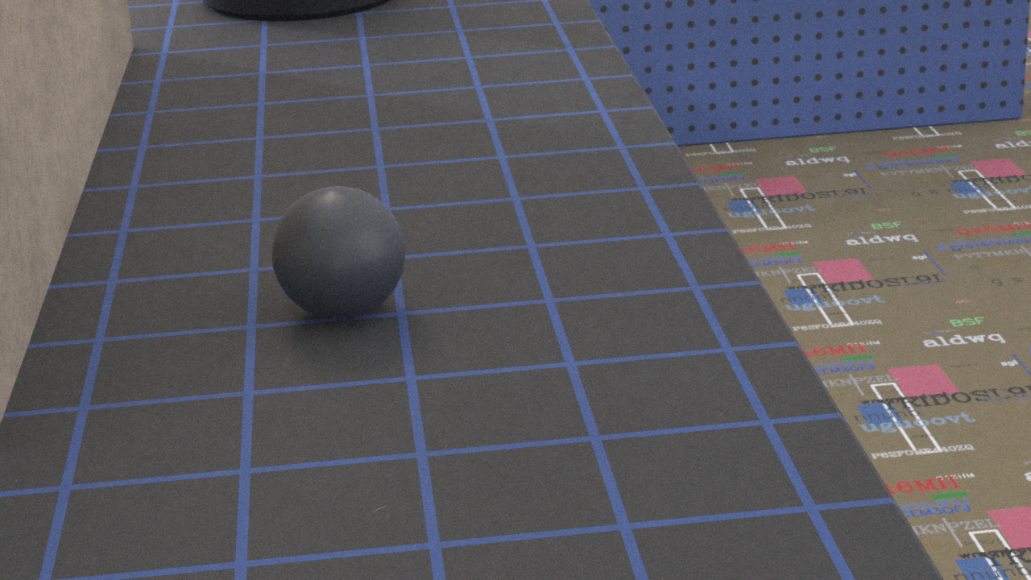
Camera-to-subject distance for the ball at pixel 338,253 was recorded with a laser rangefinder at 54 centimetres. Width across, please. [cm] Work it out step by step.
Depth = 54.0 cm, as given
Edges: (271, 252), (404, 252)
Apparent span = 404 - 271 = 133 px
Focal length: about 1830 px
Actual span = depth * apparent span / focal length = 54.0 * 133 / 1830 = 3.9 cm
